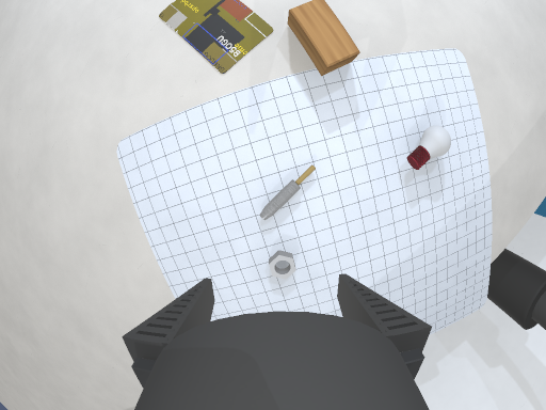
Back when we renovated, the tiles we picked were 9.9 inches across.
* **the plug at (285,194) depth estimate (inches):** 7.3
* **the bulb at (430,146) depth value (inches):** 6.5
